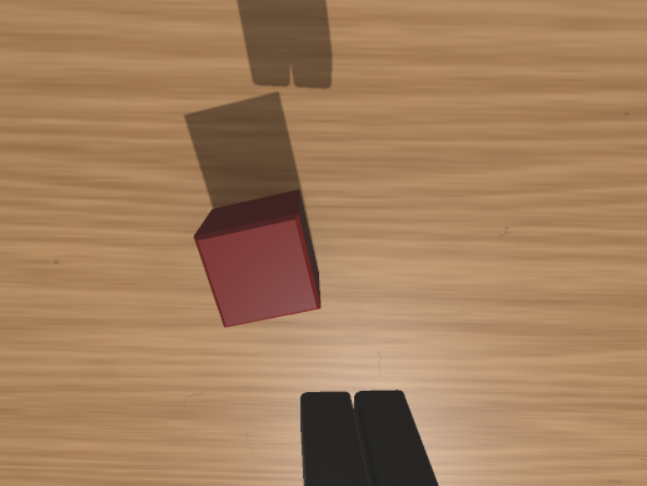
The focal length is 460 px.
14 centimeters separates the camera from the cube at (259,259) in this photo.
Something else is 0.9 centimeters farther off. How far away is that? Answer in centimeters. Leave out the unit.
14.9
